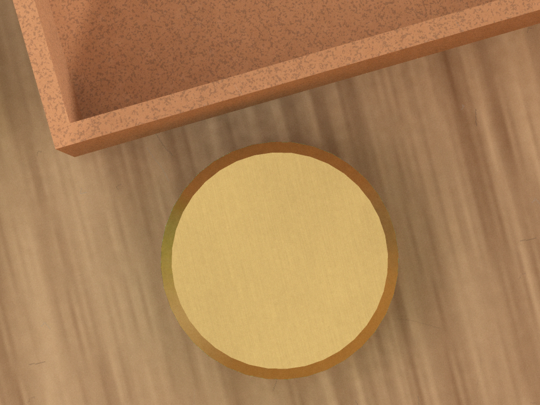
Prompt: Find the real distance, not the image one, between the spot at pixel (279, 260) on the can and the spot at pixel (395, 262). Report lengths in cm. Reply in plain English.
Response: Close to 4.1 cm.

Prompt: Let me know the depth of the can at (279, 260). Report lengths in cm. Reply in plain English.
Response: It's about 76.9 cm away.

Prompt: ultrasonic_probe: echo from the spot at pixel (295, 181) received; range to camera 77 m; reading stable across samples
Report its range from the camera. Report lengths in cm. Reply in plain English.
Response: It looks closer to 76.9 cm, so I'd double-check that 77 m.

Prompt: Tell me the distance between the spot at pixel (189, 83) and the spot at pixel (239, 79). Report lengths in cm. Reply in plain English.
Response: I'd say 7.5 cm.

